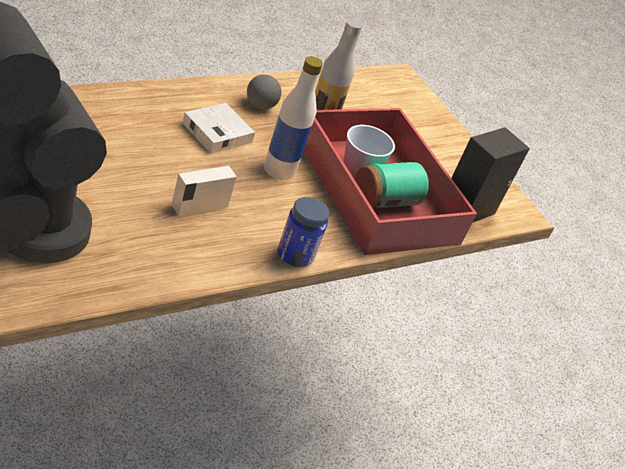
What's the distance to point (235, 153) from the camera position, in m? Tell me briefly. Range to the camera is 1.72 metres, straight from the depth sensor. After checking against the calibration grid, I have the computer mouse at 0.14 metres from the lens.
That's 1.72 metres.

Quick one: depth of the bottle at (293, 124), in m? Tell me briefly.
Depth: 1.62 metres.

